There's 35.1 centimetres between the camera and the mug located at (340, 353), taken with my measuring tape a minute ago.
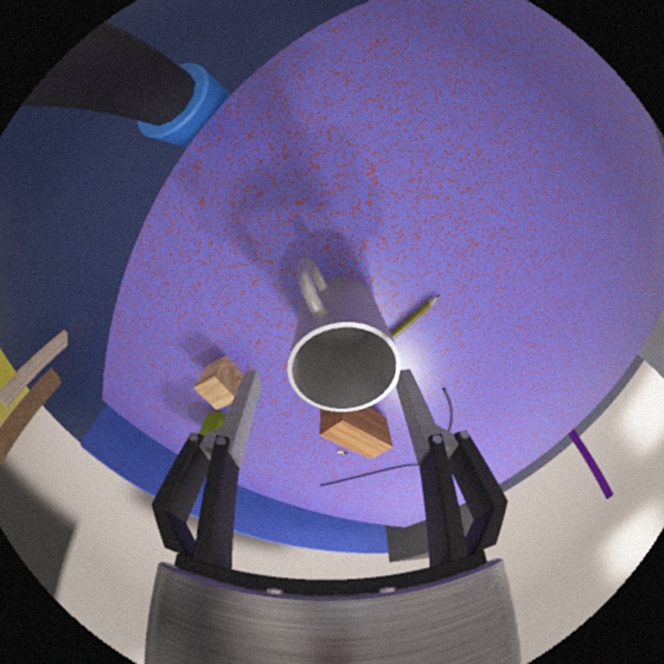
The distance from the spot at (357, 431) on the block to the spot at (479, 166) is 45.1 centimetres.
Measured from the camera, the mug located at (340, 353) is 35.1 centimetres away.
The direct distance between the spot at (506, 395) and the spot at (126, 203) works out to 203.9 centimetres.
